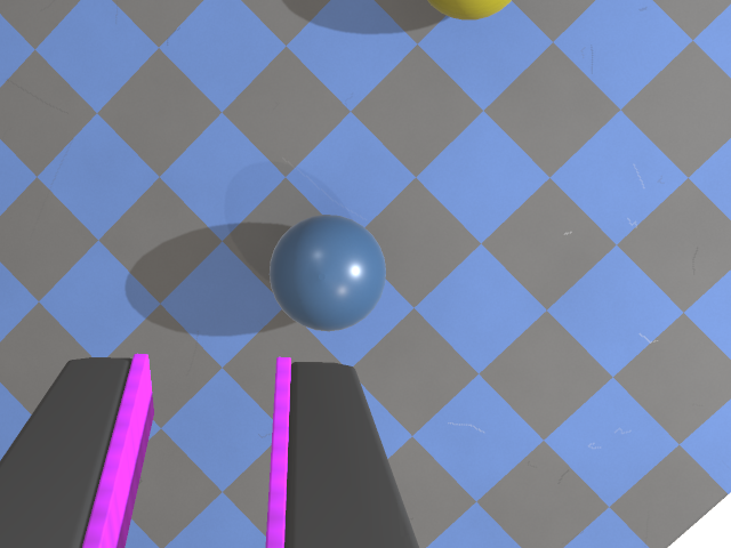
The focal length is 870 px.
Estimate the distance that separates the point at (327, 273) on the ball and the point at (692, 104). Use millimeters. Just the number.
152
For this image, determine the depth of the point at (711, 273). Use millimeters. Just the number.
333
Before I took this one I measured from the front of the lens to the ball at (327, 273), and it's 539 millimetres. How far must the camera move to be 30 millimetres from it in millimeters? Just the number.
509
